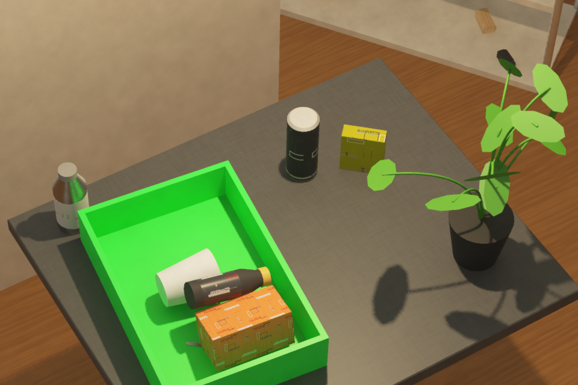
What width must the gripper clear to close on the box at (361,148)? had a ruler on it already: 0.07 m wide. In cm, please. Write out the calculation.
Real size ~ 7.0 cm (as stated)
So the width is 7.0 cm.
